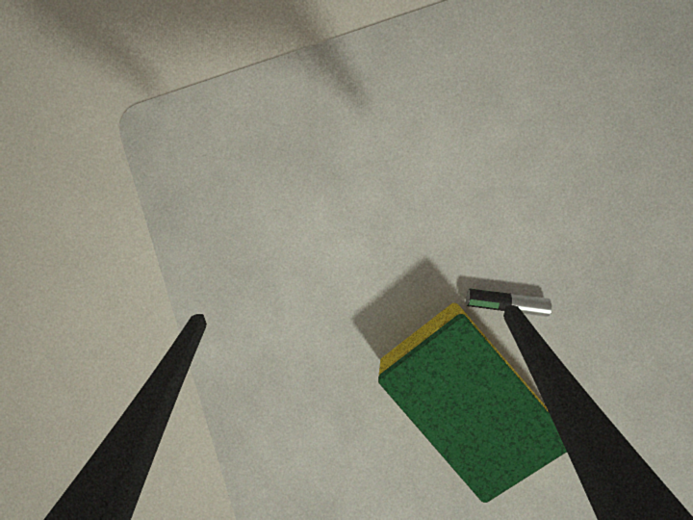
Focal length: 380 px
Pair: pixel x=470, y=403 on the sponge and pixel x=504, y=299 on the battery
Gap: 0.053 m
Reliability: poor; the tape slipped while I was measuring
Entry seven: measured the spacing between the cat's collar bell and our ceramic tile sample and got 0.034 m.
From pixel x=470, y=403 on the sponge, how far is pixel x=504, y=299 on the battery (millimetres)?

Somewhere around 60 mm.

